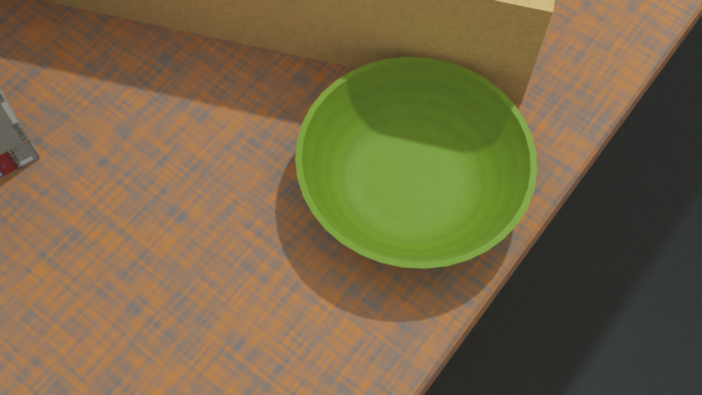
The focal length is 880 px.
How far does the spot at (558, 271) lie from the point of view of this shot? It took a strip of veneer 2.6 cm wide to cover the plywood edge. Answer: around 123.6 cm
